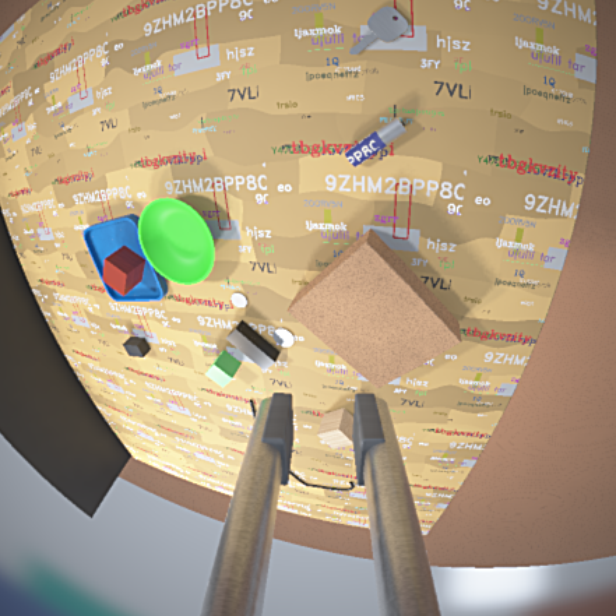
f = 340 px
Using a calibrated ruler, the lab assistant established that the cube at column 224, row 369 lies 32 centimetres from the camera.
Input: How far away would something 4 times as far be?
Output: That would be 128 centimetres.
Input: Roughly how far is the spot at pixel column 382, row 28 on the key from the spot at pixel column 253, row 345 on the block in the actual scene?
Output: It comes to 26.1 centimetres.
